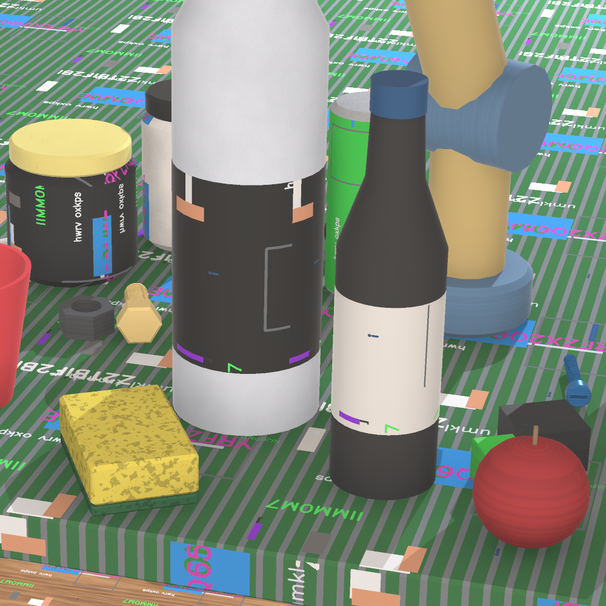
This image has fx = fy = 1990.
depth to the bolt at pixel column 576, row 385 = 119.4 cm
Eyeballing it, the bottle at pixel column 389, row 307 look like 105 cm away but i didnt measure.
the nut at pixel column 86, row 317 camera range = 126.5 cm
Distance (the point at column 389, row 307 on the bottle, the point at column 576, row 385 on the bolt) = 19.6 cm
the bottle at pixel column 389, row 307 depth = 104.5 cm
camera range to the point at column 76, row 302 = 128.7 cm
